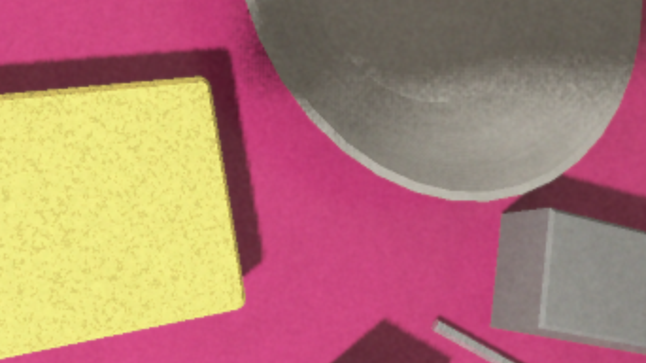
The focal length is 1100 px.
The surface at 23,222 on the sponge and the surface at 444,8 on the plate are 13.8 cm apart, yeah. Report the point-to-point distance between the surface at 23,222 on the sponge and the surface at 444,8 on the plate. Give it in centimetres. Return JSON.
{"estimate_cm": 13.8}
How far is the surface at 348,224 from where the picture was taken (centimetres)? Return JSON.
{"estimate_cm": 29}
